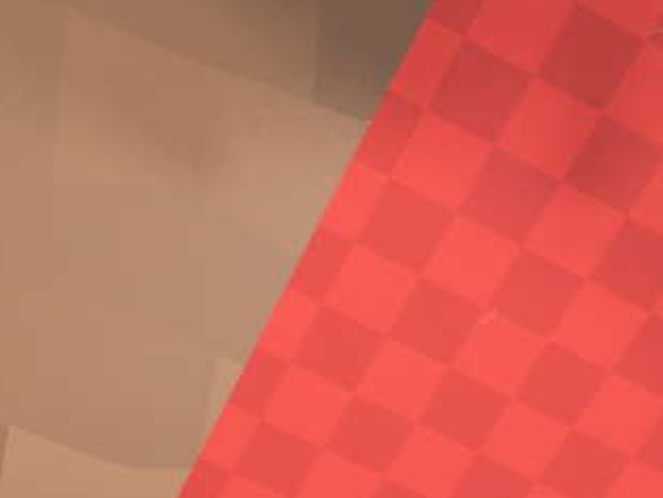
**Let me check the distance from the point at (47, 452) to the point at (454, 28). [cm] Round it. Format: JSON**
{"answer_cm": 14}

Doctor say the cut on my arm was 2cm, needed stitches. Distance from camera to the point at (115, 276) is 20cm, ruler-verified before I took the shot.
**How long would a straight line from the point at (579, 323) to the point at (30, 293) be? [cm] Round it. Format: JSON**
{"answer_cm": 12}

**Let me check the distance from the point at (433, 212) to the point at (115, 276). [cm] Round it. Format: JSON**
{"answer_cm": 7}

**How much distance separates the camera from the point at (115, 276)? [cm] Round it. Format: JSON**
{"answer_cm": 20}

